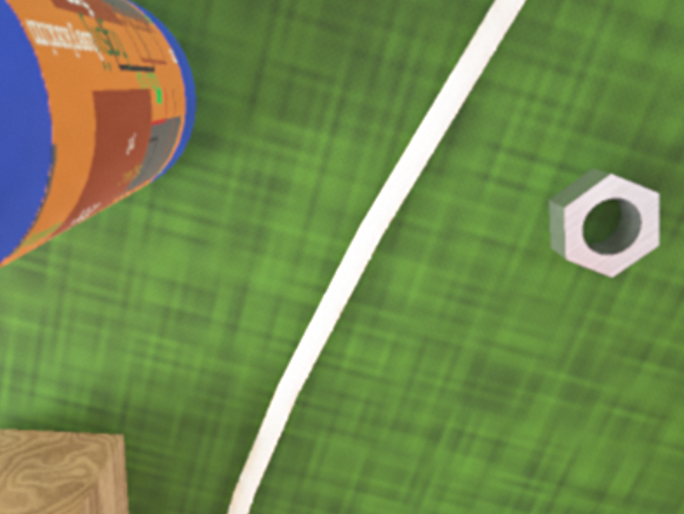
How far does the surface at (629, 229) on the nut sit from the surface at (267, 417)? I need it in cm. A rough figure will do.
12
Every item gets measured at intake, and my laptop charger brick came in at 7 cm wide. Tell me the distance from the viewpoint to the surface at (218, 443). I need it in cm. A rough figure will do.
22
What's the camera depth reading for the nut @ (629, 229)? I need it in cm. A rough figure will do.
19
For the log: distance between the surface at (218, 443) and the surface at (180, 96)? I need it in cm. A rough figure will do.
12
